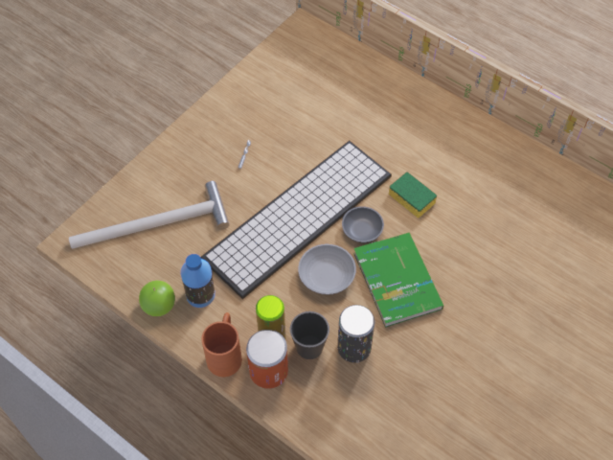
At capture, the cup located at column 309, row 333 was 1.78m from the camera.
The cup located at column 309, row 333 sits 1.78m from the camera.
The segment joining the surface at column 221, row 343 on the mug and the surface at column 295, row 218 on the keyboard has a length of 0.32m.
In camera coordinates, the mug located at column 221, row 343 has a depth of 1.77m.
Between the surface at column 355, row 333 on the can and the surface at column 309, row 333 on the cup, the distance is 0.15m.
